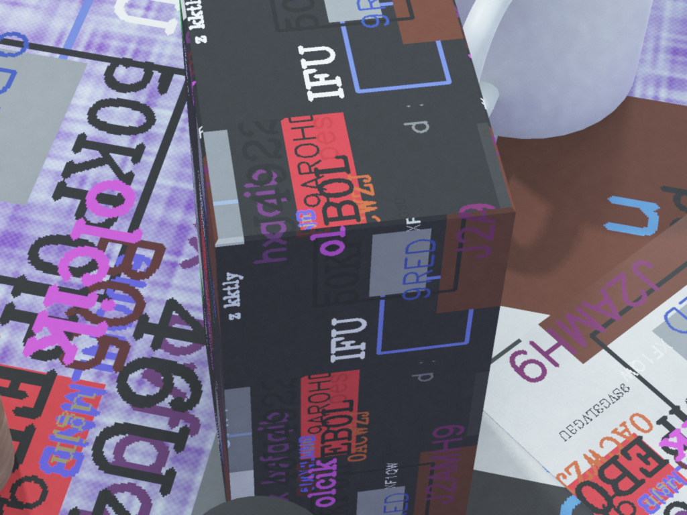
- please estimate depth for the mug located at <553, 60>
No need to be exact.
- About 54 centimeters.
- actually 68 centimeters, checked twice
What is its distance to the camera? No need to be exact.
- 68 centimeters.
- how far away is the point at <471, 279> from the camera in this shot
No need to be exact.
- About 46 centimeters.
